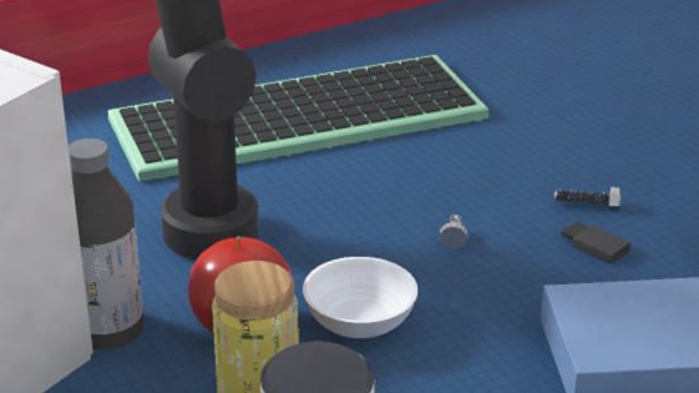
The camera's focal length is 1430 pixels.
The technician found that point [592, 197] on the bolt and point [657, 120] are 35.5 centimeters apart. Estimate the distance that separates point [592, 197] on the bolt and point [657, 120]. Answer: 35.5 centimeters
